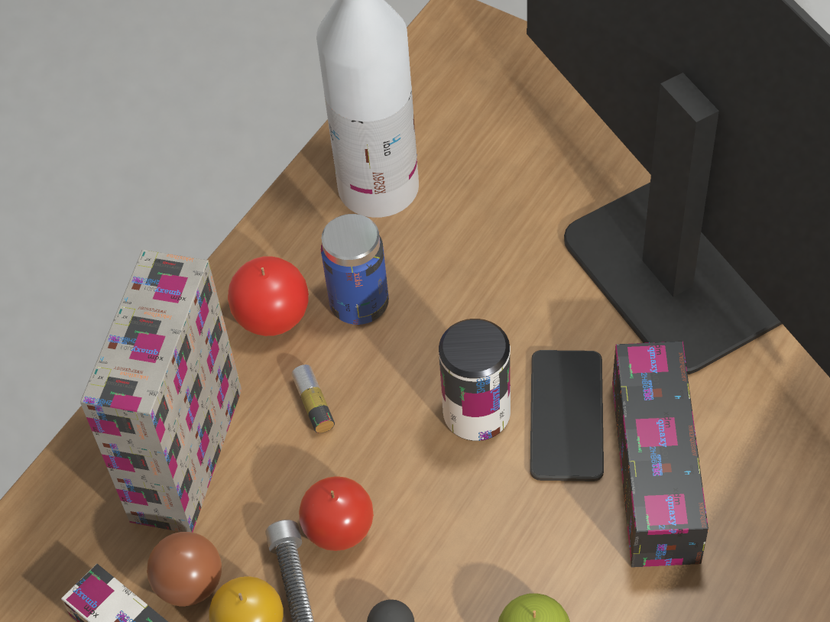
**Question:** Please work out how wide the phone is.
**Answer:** 0.07 m

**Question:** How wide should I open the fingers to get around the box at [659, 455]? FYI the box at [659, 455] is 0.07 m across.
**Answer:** 0.07 m

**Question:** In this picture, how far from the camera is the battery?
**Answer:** 1.58 m

